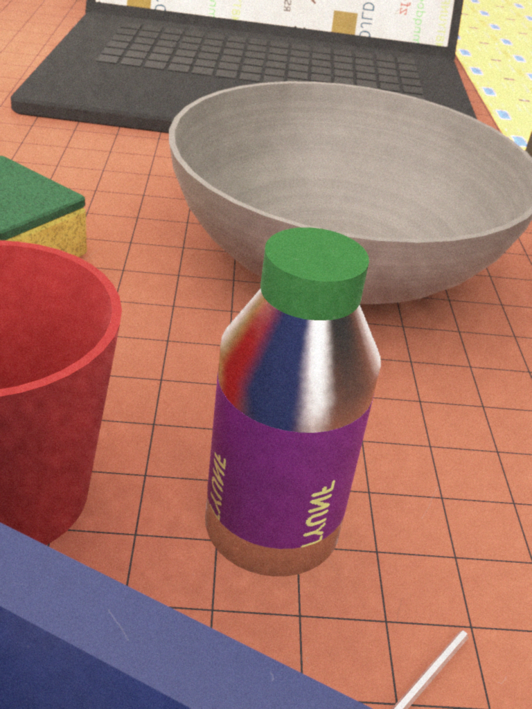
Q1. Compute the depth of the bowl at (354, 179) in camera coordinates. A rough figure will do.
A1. 0.5 meters

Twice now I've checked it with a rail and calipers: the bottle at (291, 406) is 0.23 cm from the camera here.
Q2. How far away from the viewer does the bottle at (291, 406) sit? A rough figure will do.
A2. About 0.23 meters, going by the photo. Is 0.23 cm a typo?

